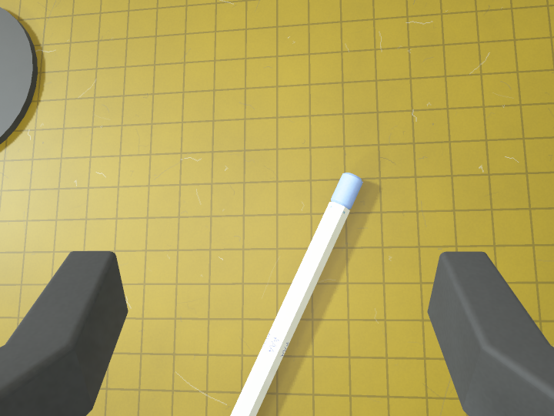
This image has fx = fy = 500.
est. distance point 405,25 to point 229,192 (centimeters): 10.8
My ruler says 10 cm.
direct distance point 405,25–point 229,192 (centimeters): 10
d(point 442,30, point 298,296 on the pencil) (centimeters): 12.2
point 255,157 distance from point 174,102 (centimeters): 4.4
